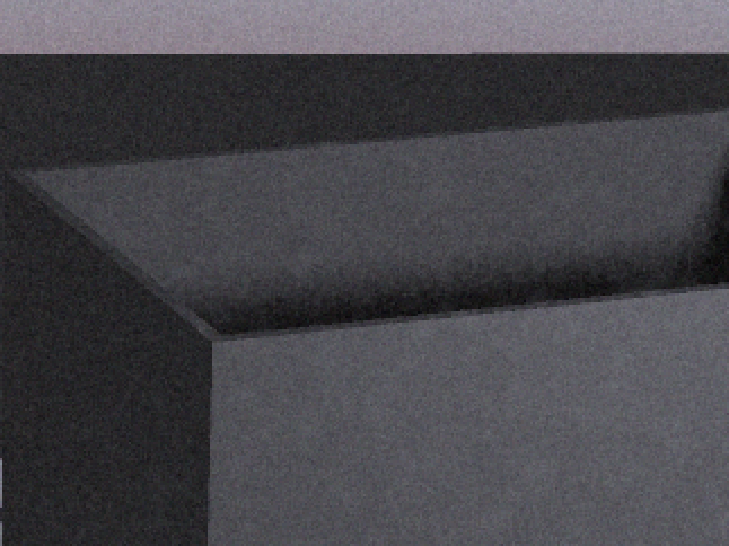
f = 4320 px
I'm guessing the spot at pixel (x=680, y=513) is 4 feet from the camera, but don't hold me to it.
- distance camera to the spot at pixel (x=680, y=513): 4.8 feet.
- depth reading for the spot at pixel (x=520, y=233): 5.3 feet.
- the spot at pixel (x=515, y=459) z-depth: 4.7 feet.
